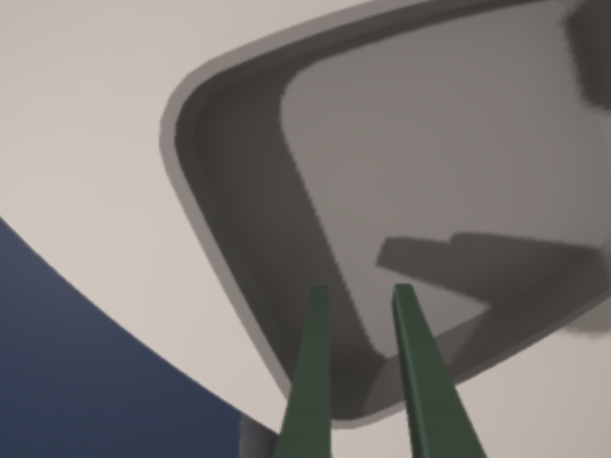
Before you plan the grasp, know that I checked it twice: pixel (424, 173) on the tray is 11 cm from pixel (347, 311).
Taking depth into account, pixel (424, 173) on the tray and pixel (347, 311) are 11 cm apart.
